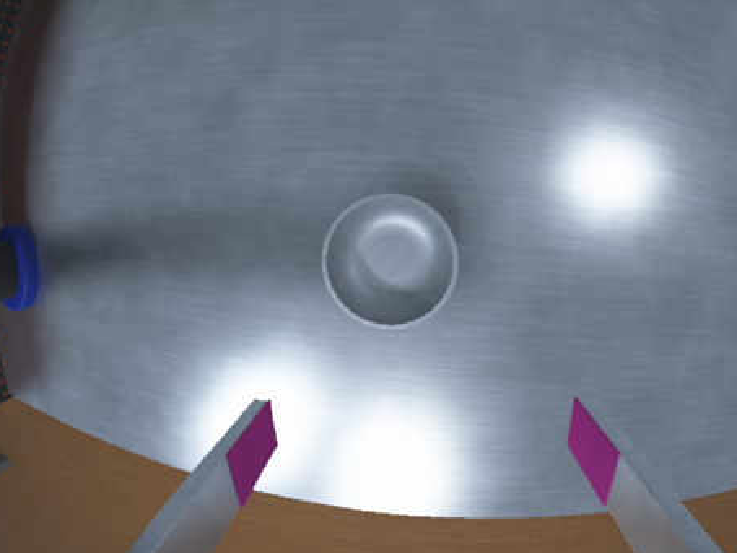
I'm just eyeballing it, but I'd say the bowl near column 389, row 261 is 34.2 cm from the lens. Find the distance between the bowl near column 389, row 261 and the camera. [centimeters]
25.7
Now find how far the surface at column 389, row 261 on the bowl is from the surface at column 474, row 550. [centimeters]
116.3
